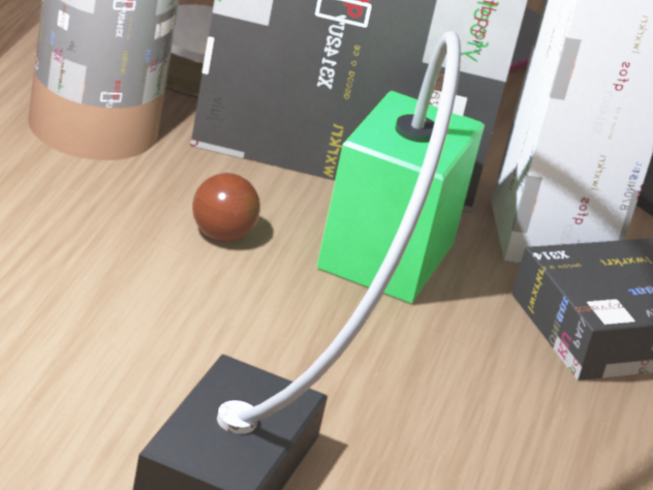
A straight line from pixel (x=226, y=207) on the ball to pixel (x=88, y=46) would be 14.2 cm long.
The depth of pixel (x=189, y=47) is 134.8 cm.
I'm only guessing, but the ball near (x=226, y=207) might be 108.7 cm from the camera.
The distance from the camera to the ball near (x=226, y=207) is 118.4 cm.
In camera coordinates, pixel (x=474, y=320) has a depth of 118.9 cm.
